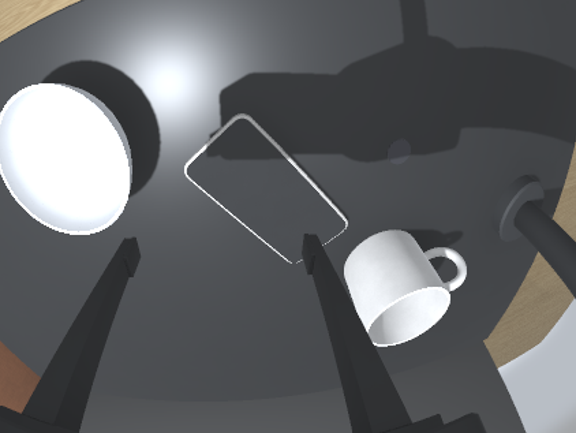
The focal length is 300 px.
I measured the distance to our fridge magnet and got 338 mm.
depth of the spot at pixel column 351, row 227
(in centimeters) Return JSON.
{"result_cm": 29.6}
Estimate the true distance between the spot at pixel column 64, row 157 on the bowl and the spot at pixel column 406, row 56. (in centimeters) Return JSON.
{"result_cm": 30.6}
